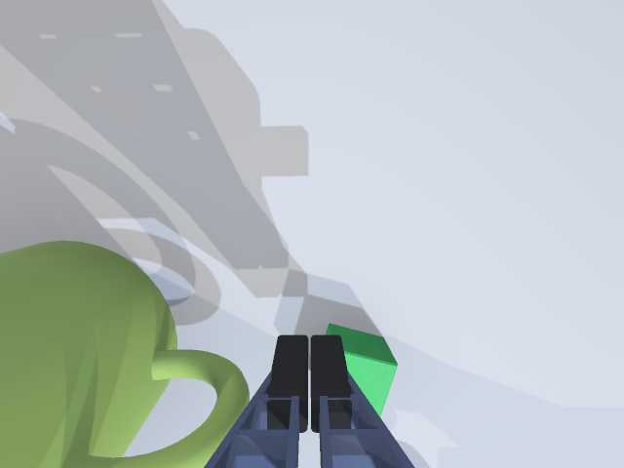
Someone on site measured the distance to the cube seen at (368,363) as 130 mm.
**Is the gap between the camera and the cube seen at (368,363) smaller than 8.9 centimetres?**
No

